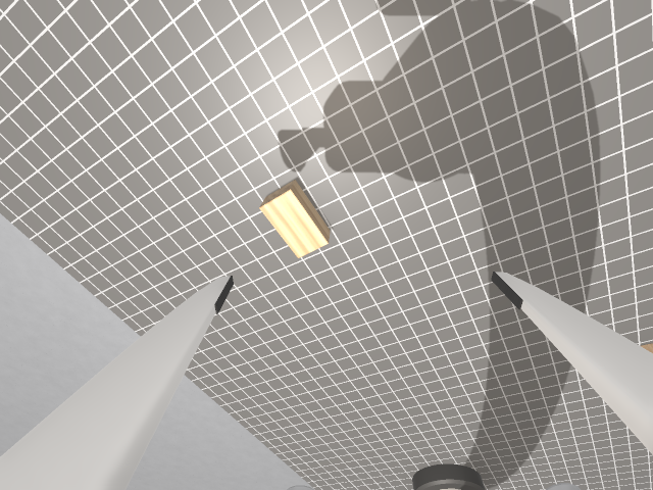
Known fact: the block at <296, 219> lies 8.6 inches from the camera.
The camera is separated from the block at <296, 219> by 8.6 inches.
